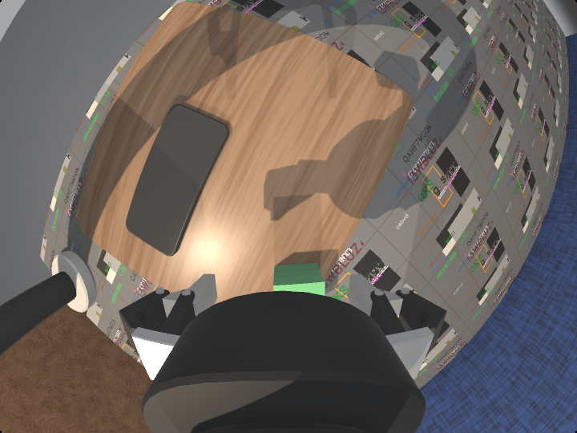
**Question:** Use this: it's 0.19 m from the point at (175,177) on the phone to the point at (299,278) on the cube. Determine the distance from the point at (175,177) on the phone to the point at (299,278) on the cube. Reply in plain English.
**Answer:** A string stretched from the point at (175,177) on the phone to the point at (299,278) on the cube would measure 0.19 m.

